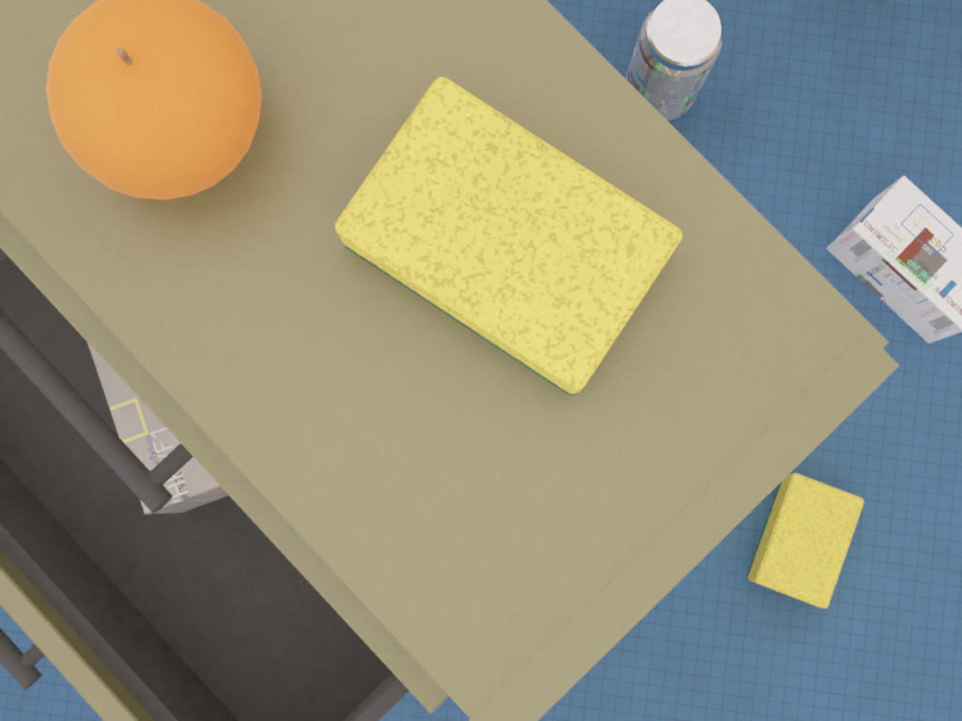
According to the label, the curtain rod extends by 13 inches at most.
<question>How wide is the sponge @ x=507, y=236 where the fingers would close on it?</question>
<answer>2.7 inches</answer>
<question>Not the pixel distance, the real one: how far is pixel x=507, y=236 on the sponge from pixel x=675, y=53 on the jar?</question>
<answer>23.5 inches</answer>
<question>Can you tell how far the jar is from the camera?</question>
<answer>38.1 inches</answer>
